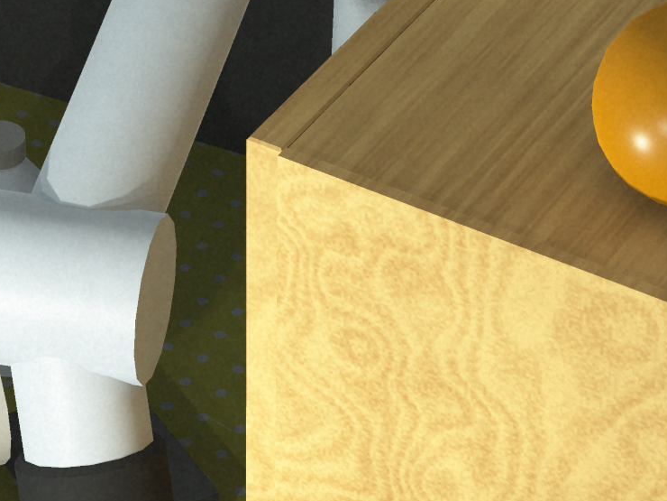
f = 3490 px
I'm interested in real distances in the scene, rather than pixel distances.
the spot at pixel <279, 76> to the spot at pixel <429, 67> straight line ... 1001 mm
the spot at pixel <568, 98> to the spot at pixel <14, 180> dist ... 864 mm
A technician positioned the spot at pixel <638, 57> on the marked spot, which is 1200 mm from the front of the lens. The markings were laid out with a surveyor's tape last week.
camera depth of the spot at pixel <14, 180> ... 2169 mm
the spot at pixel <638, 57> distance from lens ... 1200 mm
